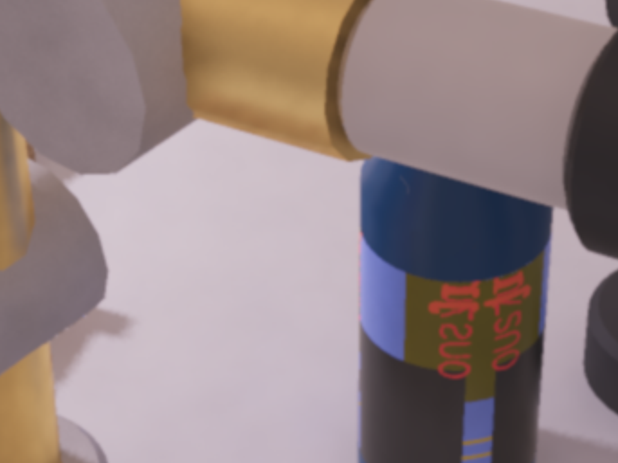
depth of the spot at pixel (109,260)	105 cm.
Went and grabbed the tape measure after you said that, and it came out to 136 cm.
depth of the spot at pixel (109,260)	136 cm.
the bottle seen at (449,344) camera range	111 cm.
